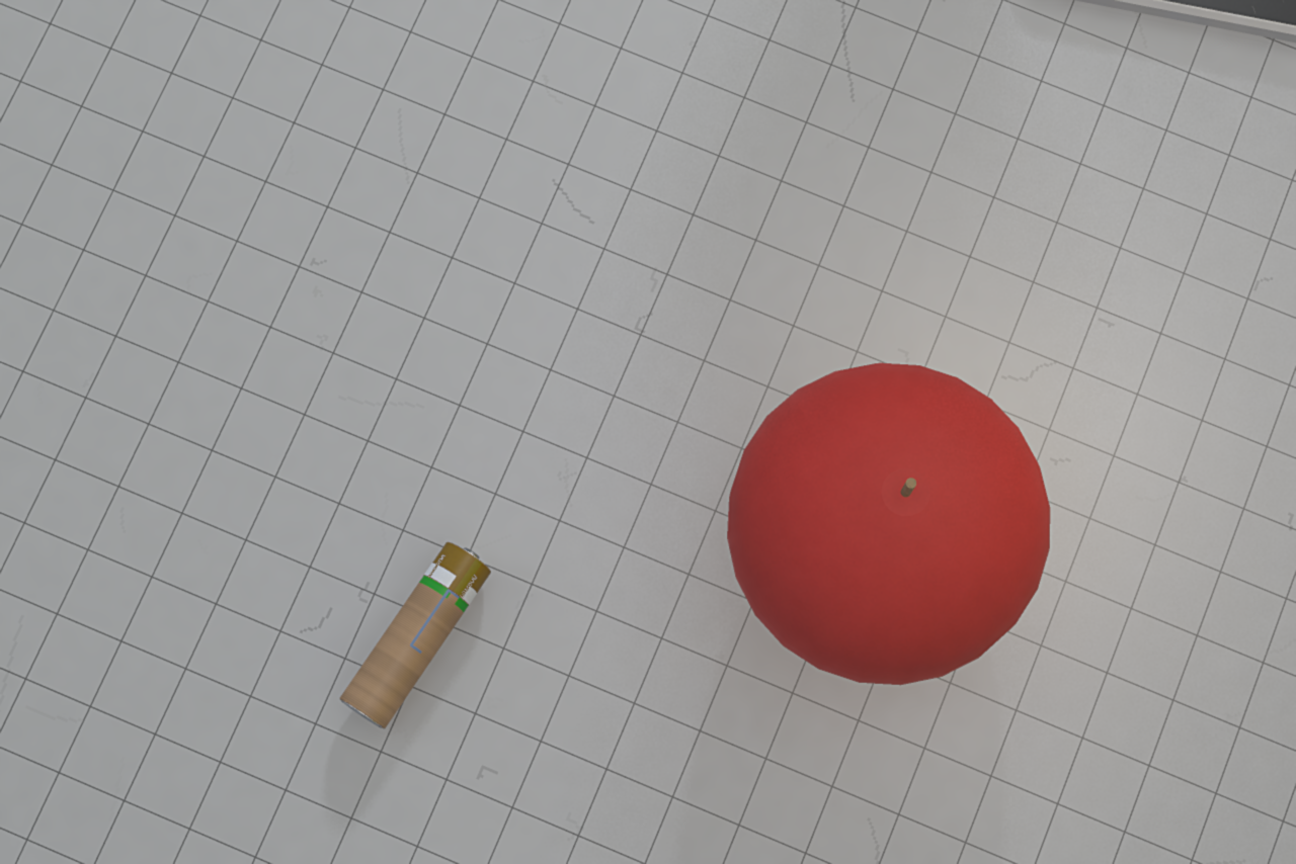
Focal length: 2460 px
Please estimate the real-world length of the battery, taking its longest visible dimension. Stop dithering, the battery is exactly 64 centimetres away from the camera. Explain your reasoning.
Distance ≈ 64.0 cm (given)
Opposite edges: (360, 715), (472, 551)
Size in the image = √((472 − 360)² + (715 − 551)²) = 199 px
True size = distance × size in the image ÷ focal length = 64.0 × 199 ÷ 2460 = 5.2 cm
